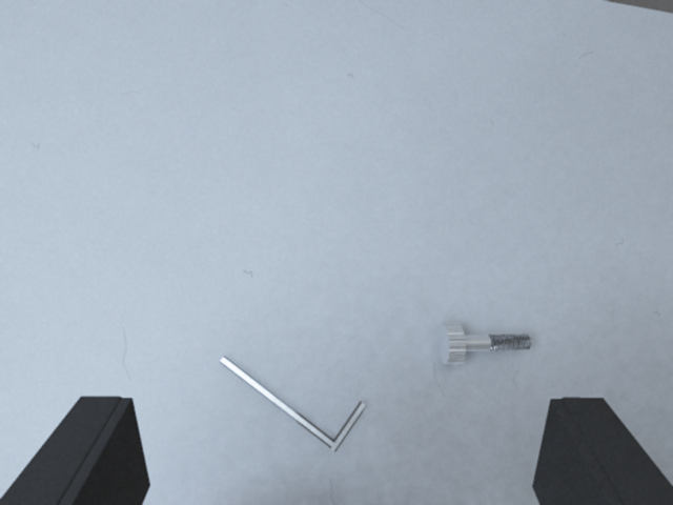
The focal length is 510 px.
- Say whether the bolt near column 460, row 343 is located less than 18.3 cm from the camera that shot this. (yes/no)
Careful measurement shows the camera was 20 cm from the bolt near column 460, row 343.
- no
